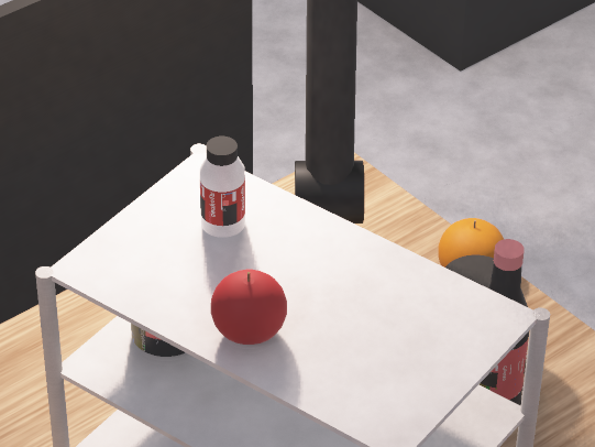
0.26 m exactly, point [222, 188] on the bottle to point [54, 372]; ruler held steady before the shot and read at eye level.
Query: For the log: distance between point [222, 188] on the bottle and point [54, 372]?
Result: 0.26 m
